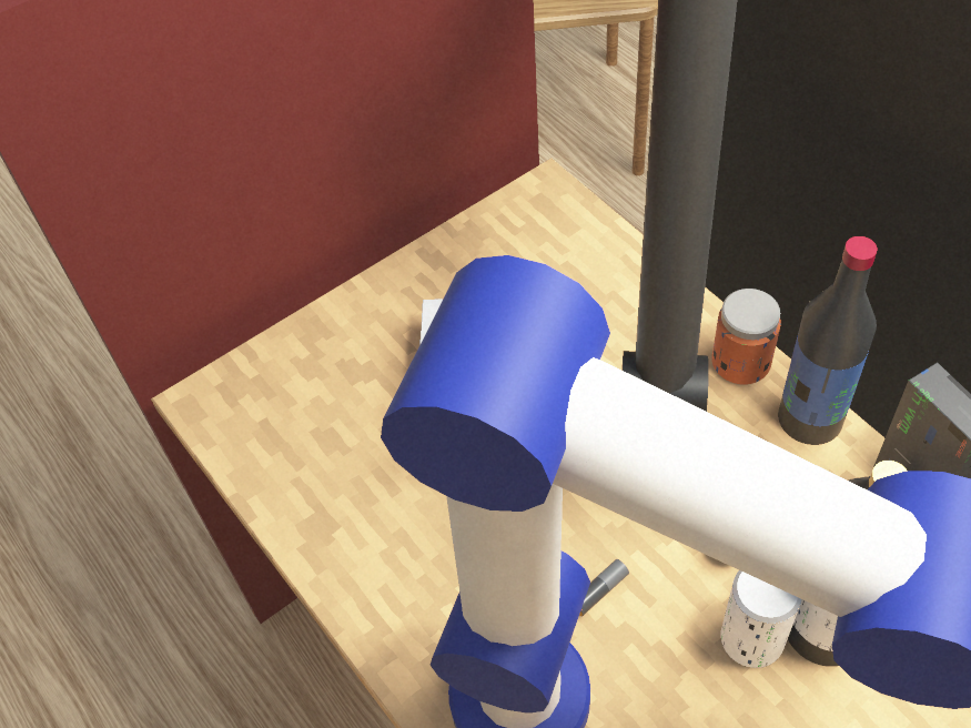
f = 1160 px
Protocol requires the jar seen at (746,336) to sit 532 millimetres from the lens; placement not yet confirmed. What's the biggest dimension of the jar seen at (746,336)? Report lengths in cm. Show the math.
Depth ≈ 135.5 cm
Edge pixels: (736, 383), (755, 290)
Size in pixels = √((755 - 736)² + (383 - 290)²) = 95 px
Real size = depth · size in pixels / focal length = 135.5 · 95 / 1160 = 11.1 cm
